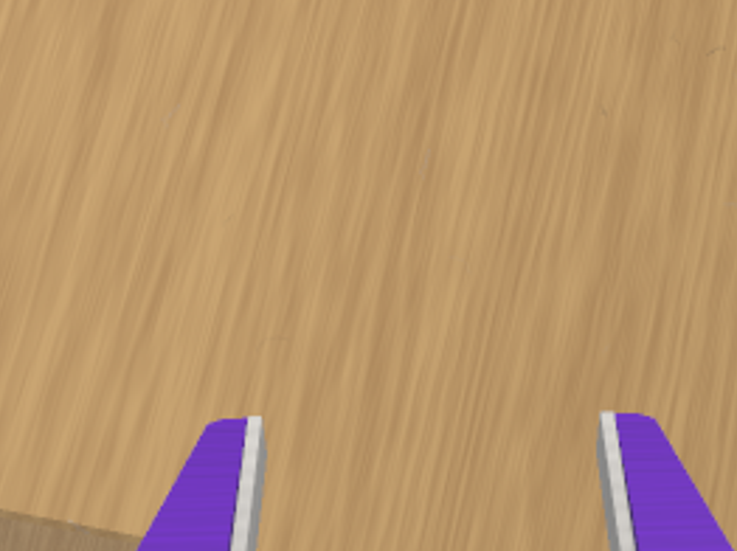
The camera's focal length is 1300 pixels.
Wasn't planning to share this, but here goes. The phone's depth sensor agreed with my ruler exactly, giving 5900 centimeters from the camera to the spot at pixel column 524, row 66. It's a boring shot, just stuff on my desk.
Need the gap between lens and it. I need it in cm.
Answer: 5900 centimeters can't be right. It looks like about 35.7 centimeters.
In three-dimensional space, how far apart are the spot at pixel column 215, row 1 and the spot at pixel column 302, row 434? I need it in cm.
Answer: 11.1 centimeters
